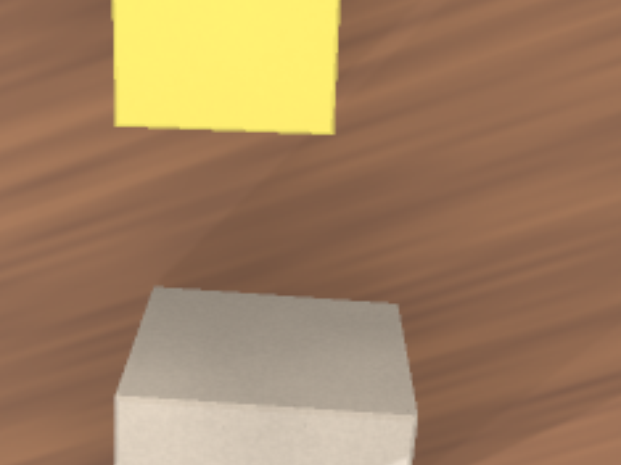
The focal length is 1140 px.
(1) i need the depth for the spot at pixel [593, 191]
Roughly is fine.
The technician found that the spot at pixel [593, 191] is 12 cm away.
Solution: 12 cm
